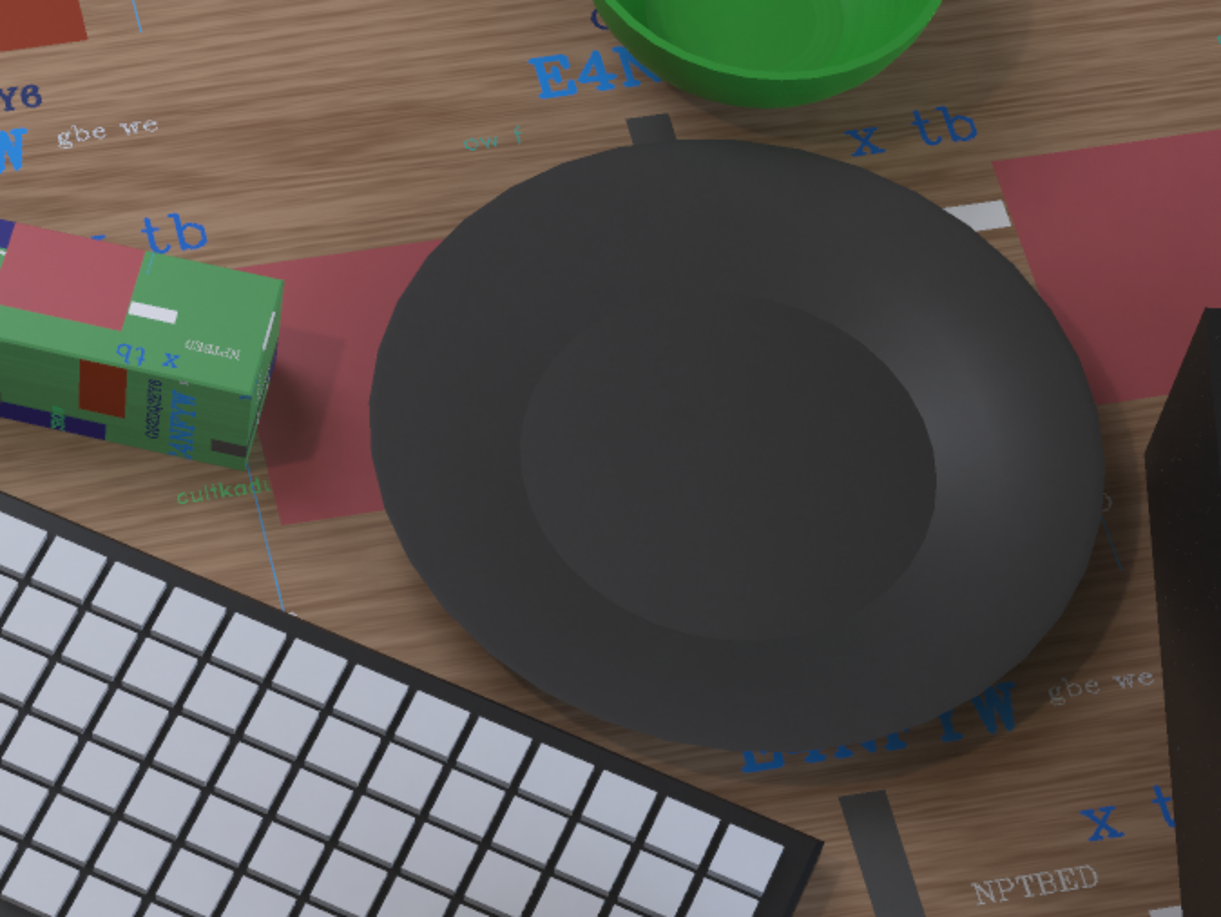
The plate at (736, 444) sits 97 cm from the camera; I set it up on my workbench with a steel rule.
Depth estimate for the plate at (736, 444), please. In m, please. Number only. 0.97
